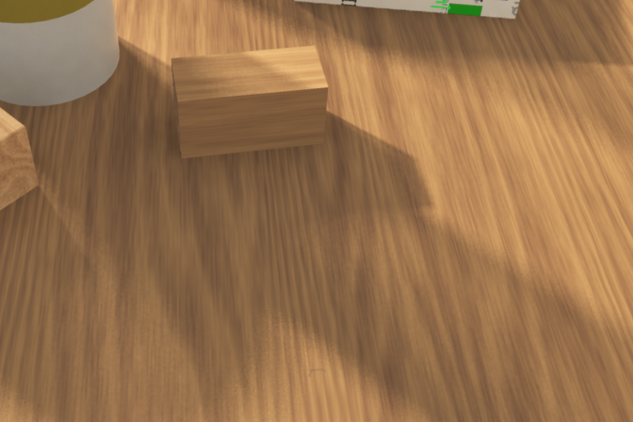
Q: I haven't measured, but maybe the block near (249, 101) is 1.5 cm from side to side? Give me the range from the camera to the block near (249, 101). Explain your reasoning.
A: True span ≈ 3.7 cm
Edges: (247, 52), (256, 150)
Apparent span = √((256 − 247)² + (150 − 52)²) = 98 px
Focal length ≈ 920 px
Depth = focal length × true span / apparent span = 920 × 3.7 / 98 = 34.7 cm
